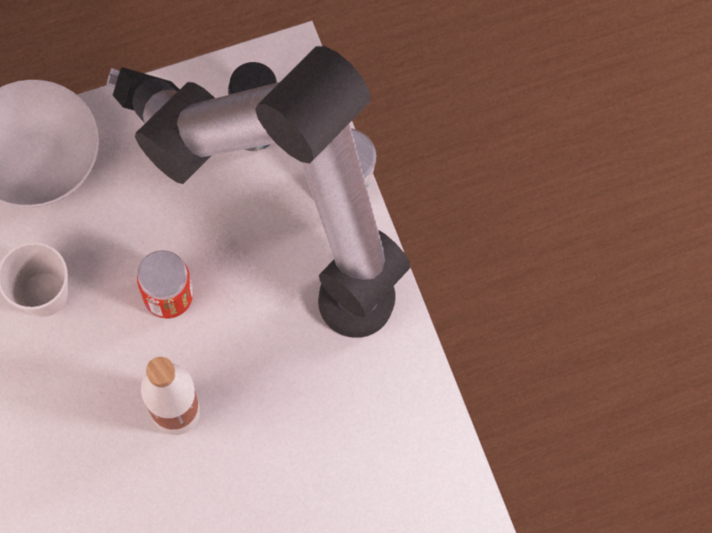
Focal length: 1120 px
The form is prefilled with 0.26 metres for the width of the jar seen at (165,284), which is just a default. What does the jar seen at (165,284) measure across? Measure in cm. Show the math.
Depth ≈ 135.0 cm
Endpoints: (140, 290), (189, 278)
Size in pixels = √((189 − 140)² + (290 − 278)²) = 50 px
True size = depth × size in pixels / focal length = 135.0 × 50 / 1120 = 6.0 cm
